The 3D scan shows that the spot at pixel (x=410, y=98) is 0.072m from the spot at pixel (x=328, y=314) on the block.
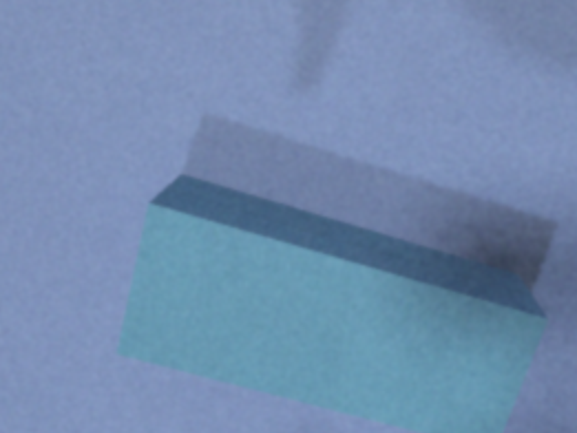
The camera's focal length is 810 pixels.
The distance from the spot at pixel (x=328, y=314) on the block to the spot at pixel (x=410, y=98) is 0.072m.
